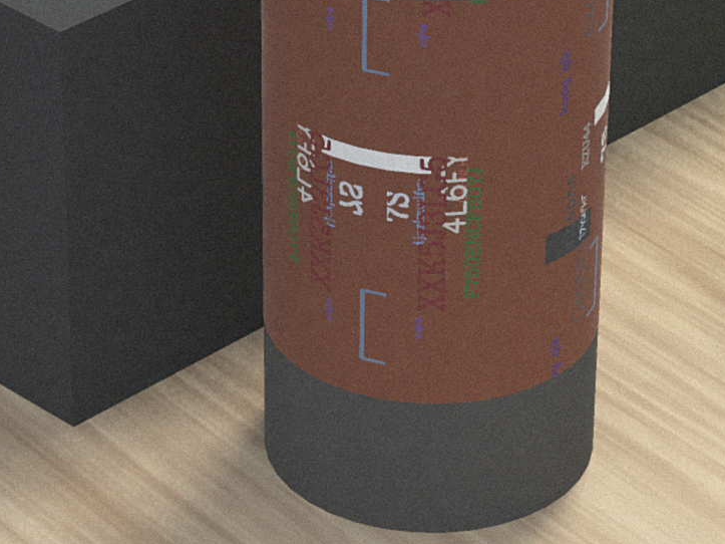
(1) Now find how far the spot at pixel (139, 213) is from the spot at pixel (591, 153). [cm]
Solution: 13.2 cm
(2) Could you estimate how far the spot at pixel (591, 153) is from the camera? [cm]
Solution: 103 cm
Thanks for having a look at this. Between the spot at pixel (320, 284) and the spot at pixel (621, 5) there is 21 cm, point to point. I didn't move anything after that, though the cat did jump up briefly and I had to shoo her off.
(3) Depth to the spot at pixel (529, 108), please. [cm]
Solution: 98.4 cm
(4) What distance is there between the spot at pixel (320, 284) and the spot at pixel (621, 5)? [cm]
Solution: 21 cm
